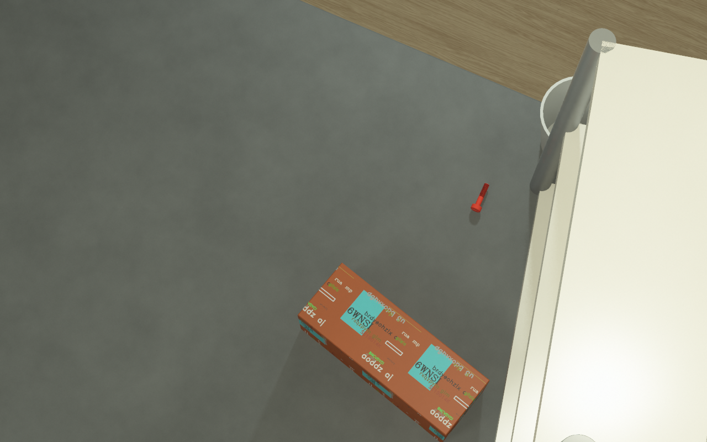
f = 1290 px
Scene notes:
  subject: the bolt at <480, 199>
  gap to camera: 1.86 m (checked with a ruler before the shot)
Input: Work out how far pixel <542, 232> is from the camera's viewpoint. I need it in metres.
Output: Approximately 1.836 meters.
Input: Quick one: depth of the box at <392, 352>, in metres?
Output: Approximately 1.713 meters.
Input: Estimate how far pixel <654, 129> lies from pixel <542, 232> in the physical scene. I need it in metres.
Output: Approximately 0.499 meters.
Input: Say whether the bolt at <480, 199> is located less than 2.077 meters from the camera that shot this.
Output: Yep.
